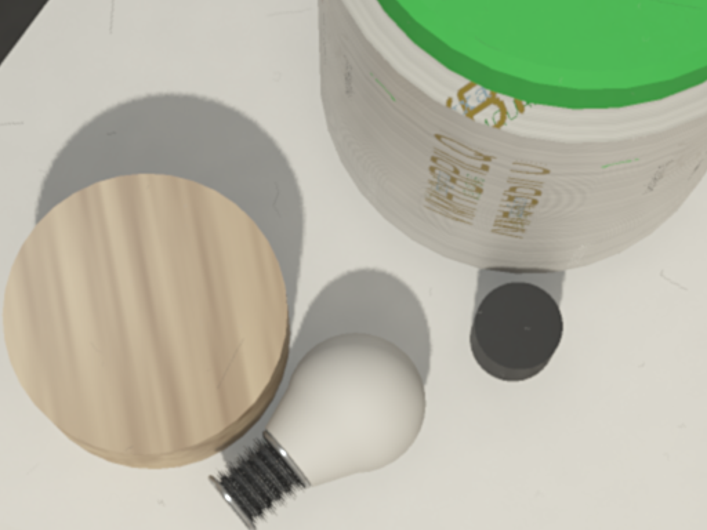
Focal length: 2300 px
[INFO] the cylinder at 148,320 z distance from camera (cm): 41.5
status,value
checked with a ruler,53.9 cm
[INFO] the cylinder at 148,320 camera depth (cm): 53.9
